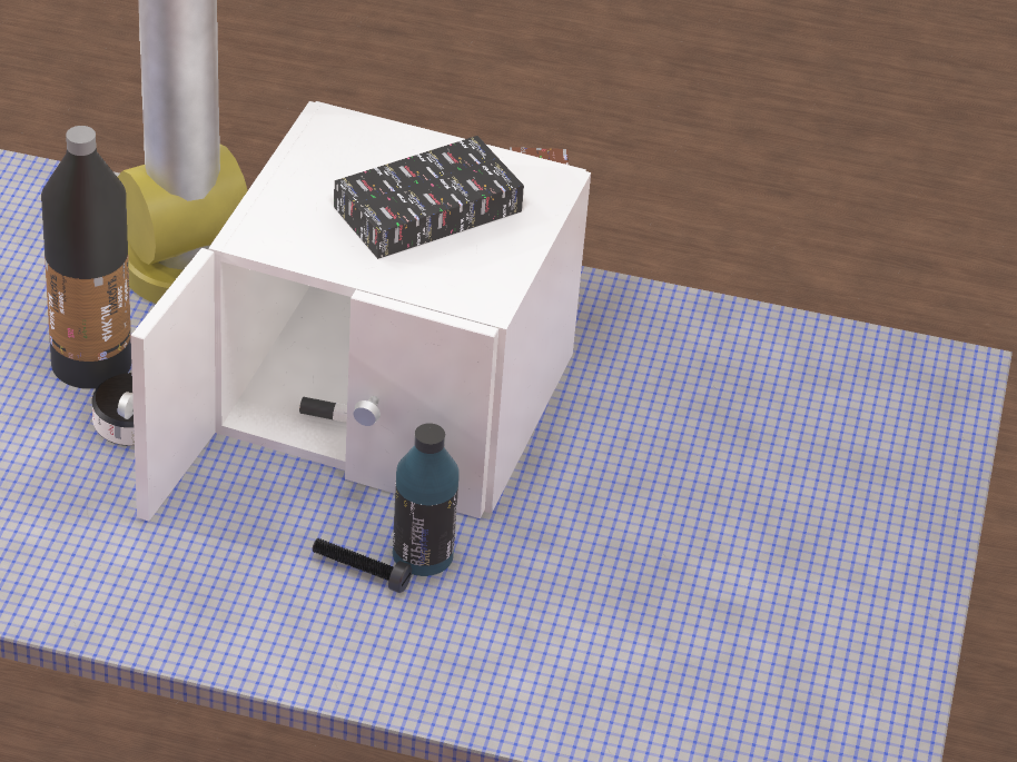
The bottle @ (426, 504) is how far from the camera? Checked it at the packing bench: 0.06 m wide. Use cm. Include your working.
Actual size = 6.0 cm (your figure)
Opposite edges: (395, 497), (457, 501)
Size in the image = √((457 - 395)² + (501 - 497)²) = 62 px
Focal length ≈ 2850 px
Depth = focal length · actual size / size in the image = 2850 · 6.0 / 62 = 275.8 cm
